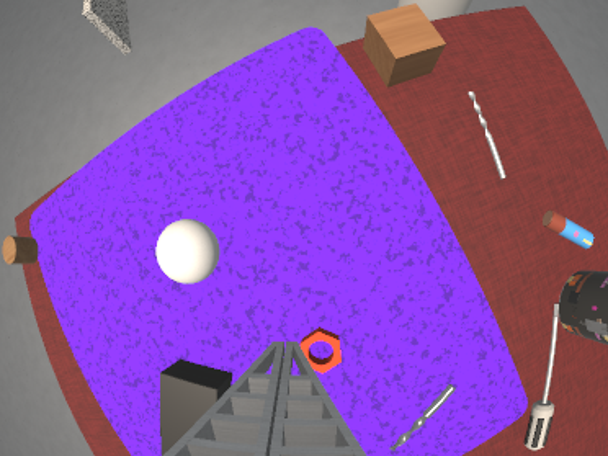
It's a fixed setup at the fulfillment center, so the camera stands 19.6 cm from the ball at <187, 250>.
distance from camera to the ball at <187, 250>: 19.6 cm.
